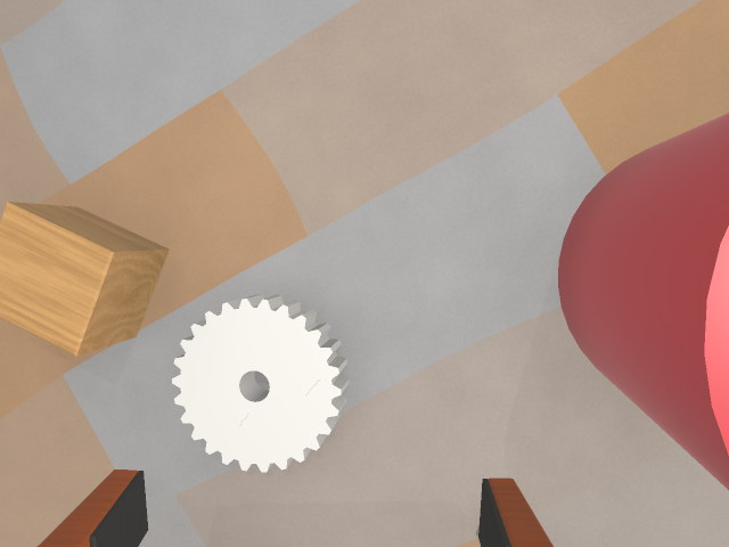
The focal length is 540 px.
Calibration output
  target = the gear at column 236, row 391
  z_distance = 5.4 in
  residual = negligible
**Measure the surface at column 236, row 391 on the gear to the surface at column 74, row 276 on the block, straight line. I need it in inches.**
about 1.8 in

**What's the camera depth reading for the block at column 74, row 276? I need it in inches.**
about 4.9 in

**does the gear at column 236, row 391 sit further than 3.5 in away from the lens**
yes

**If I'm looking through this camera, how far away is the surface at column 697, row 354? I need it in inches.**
about 2.3 in

